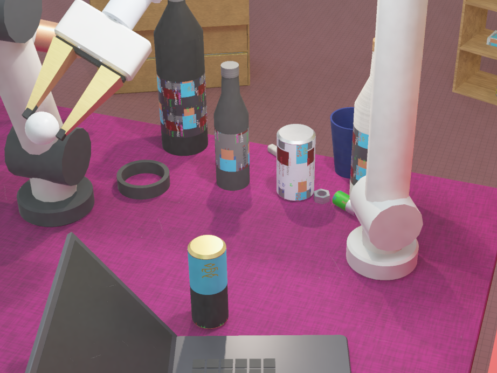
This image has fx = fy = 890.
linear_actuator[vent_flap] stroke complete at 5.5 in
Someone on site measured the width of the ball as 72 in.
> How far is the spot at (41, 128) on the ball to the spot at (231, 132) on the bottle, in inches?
17.3 in
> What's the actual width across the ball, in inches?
Roughly 1.6 in. The 72 in figure must have the wrong number or unit.
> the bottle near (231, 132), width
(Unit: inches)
2.3 in
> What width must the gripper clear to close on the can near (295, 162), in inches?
2.5 in
